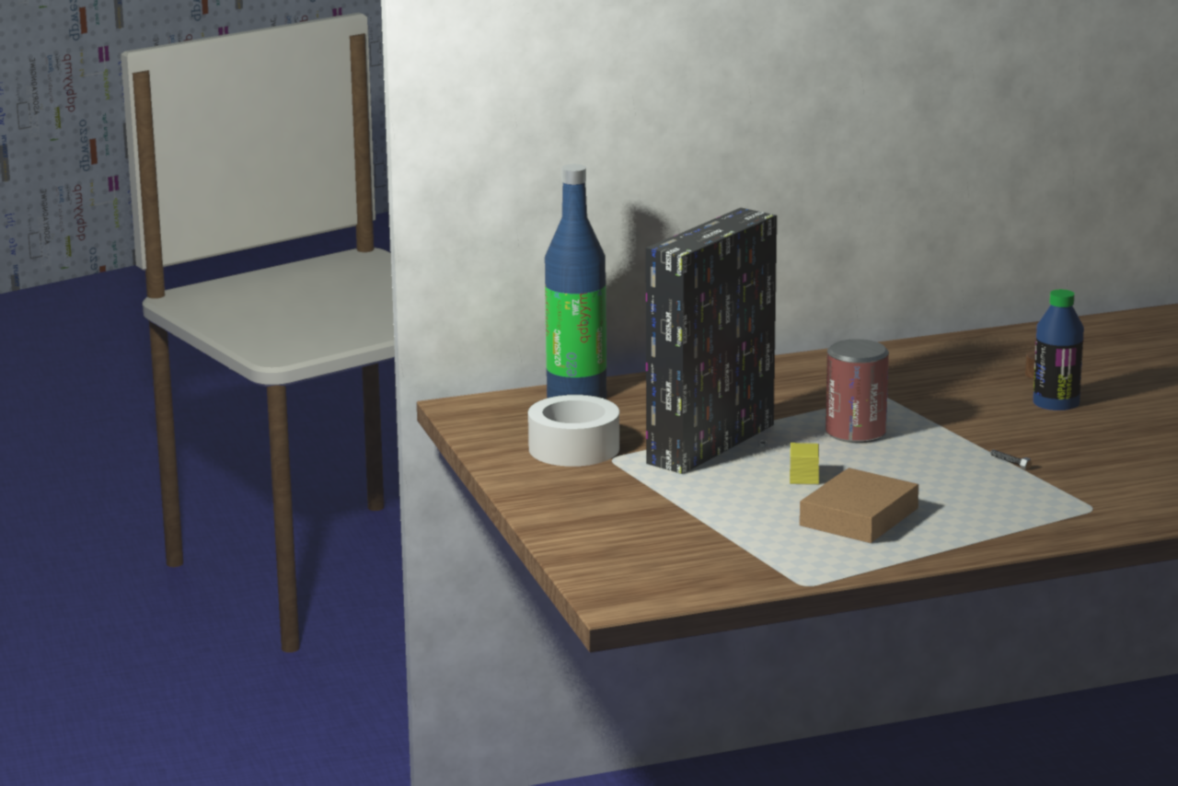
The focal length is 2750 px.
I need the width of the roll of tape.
11 cm
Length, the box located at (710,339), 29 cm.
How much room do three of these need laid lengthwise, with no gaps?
87 cm
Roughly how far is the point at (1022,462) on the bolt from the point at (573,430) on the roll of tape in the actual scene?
54 cm
